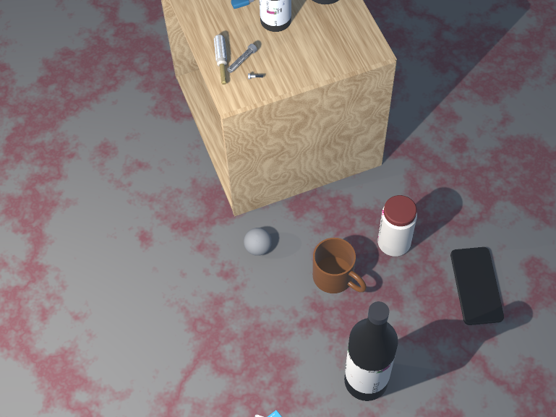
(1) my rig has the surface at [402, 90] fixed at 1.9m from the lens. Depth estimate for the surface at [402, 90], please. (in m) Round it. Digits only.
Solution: 1.9
